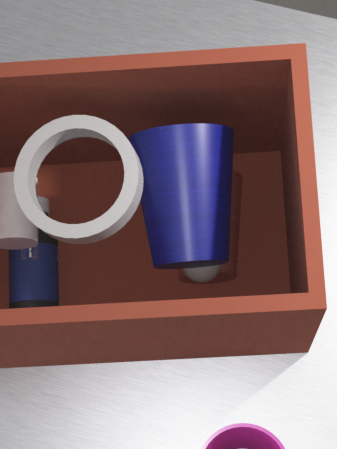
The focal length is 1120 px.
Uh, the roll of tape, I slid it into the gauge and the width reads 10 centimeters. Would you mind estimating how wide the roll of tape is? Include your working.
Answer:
Real size = 10.0 cm (as stated)
So the width is 10.0 cm.
